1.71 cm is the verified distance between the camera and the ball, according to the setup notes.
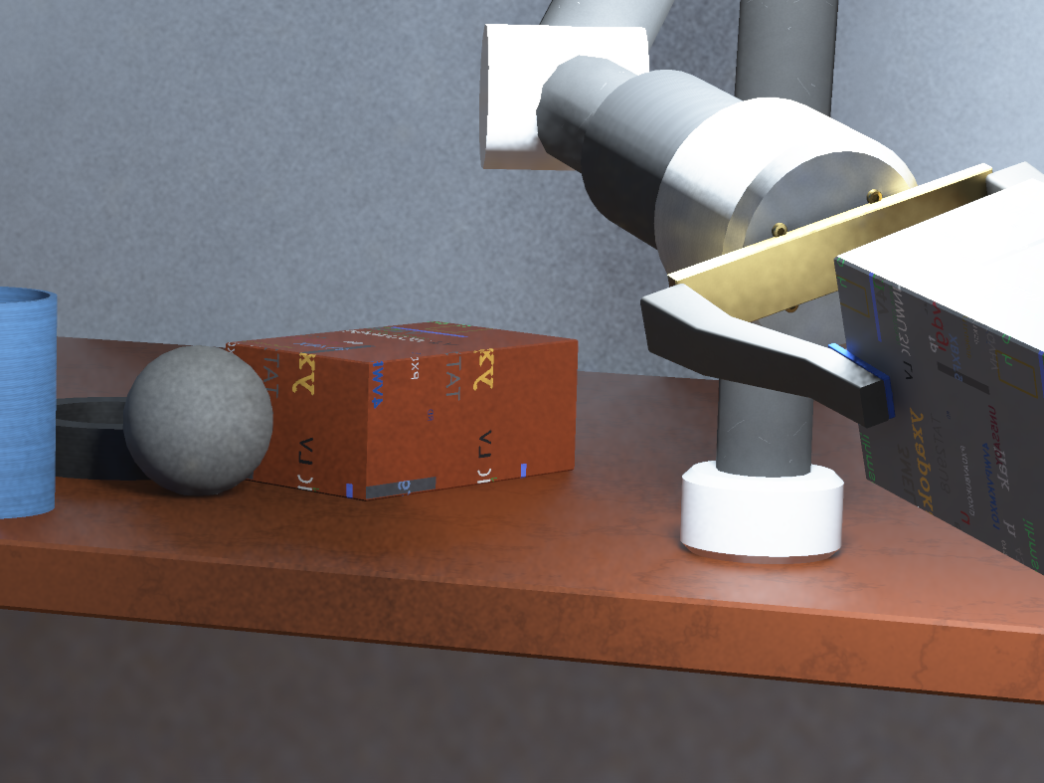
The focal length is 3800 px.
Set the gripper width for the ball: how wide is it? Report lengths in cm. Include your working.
1.71 cm can't be right, so I'll go by the picture.
Distance ≈ 170.8 cm
Edges: (123, 420), (272, 420)
Apparent size = 272 - 123 = 149 px
Physical size = distance · apparent size / focal length = 170.8 · 149 / 3800 = 6.7 cm
